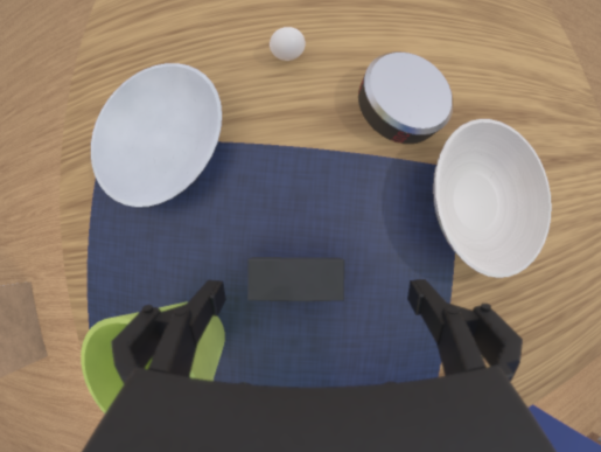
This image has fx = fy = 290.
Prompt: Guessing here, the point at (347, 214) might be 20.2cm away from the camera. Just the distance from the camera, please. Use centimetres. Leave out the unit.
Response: 23.8

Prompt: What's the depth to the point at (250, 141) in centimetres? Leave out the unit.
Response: 24

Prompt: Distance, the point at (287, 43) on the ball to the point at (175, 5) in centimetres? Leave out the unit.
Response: 17.7

